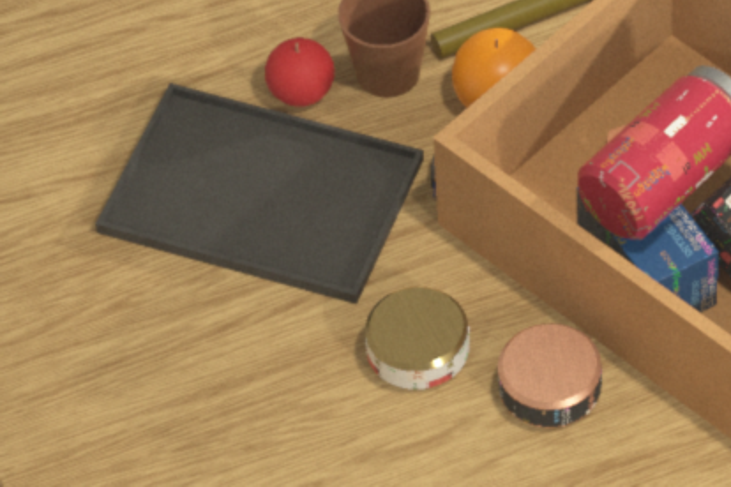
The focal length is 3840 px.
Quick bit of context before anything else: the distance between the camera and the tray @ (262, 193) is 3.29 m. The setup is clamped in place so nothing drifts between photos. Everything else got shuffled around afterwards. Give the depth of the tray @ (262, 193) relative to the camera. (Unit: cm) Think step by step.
Depth ~ 329.0 cm (as stated)
There's nothing to calculate: the depth is 329.0 cm.
